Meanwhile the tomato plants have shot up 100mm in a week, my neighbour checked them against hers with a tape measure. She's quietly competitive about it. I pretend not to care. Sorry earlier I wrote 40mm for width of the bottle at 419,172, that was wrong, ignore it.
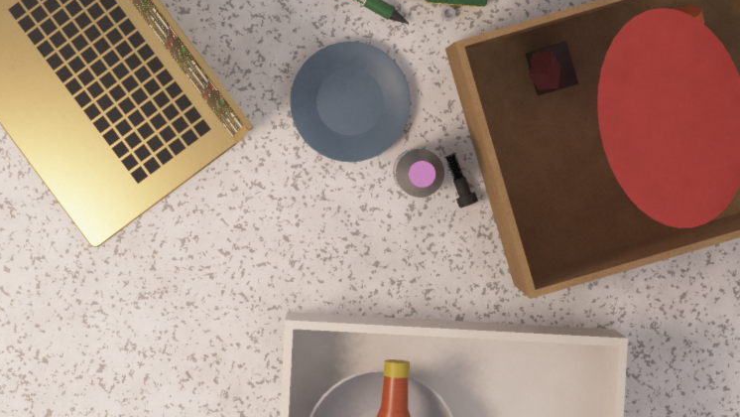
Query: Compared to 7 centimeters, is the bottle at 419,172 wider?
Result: nope
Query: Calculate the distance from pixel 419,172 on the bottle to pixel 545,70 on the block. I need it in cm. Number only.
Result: 21
